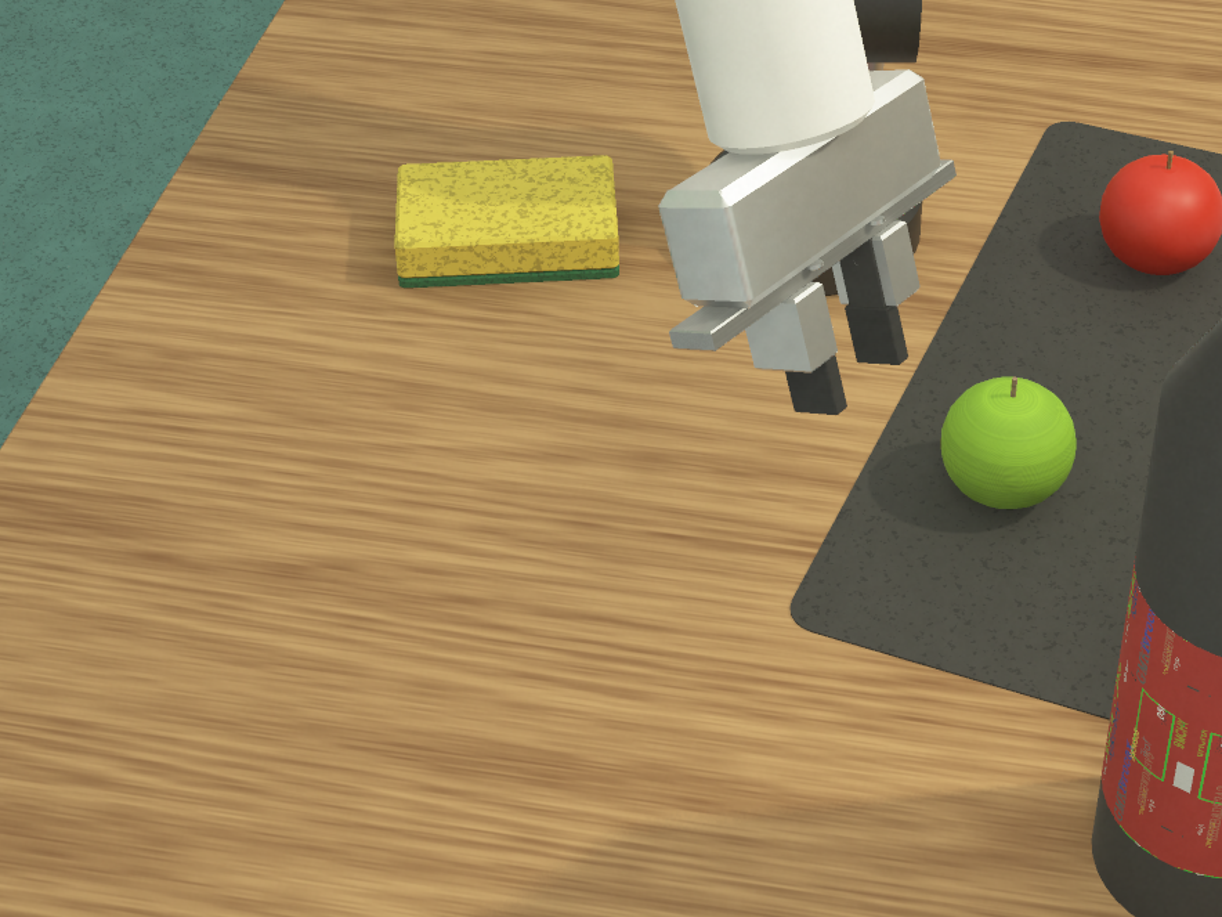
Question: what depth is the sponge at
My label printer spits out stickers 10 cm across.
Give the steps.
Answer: Actual size: about 11.3 cm
Endpoints: (396, 226), (616, 216)
Size in the image = sqrt((616 - 396)^2 + (226 - 216)^2) = 220 px
Focal length: about 2360 px
Distance from the camera = focal length * actual size / size in the image = 2360 * 11.3 / 220 = 121.2 cm
